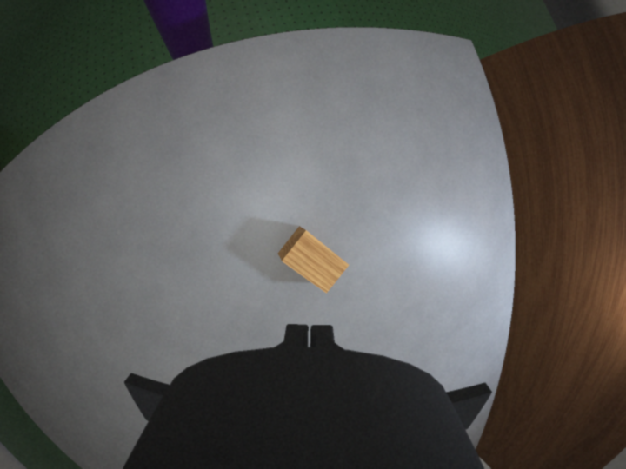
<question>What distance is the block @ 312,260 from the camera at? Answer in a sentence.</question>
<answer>The block @ 312,260 has a depth from the camera of 0.218 m.</answer>
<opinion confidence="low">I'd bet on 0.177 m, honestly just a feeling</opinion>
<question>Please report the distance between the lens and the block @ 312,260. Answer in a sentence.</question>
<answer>Seen from the camera, the block @ 312,260 lies at a depth of 0.218 m.</answer>
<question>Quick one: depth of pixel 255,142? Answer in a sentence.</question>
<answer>The distance between the lens and pixel 255,142 is 0.216 m.</answer>
